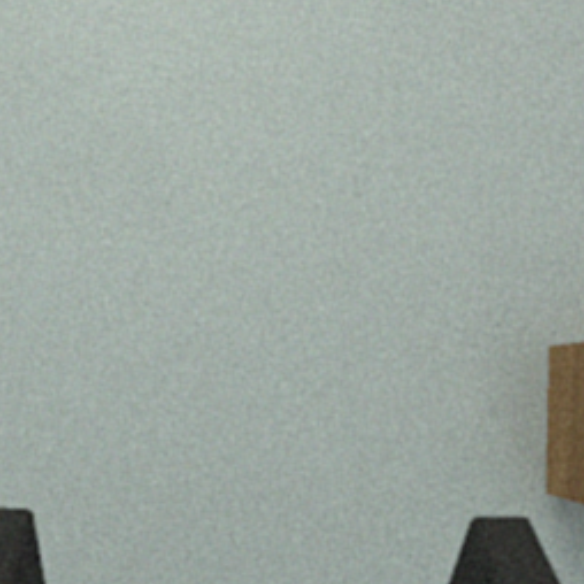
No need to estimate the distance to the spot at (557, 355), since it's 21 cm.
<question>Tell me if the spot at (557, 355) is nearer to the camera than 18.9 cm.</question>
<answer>No</answer>
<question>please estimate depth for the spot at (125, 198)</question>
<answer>20.4 cm</answer>
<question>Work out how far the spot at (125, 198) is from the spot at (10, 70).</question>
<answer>4.8 cm</answer>
